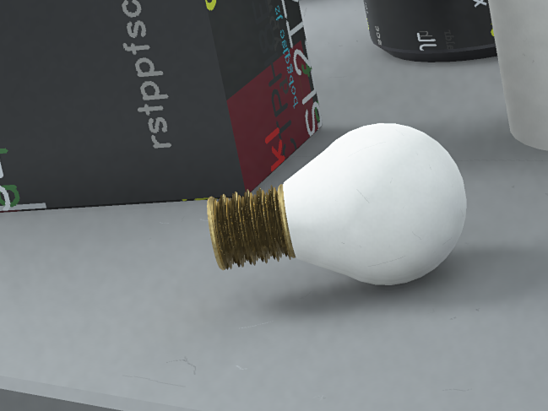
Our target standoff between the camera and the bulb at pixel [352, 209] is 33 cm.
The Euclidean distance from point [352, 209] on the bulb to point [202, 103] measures 10 cm.
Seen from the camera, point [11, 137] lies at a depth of 58 cm.
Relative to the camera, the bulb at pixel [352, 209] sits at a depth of 46 cm.
